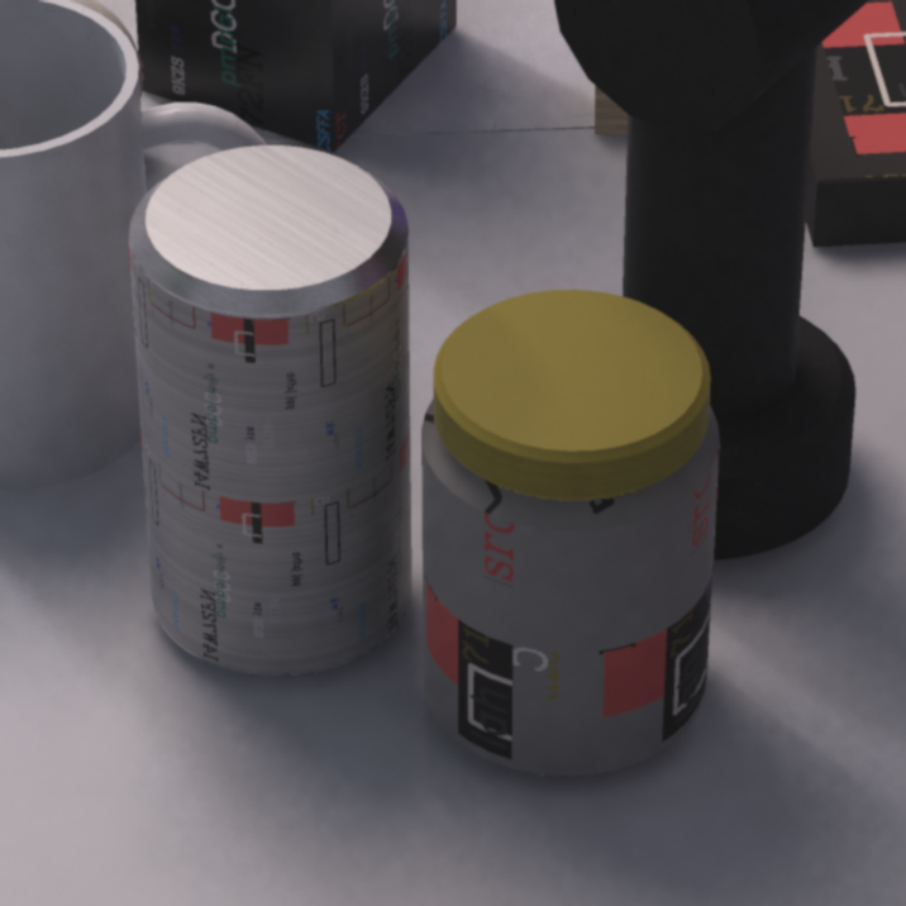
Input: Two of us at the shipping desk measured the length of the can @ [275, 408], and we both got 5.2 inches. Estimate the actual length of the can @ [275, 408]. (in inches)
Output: 5.2 inches
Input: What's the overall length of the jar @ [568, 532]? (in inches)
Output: 4.6 inches
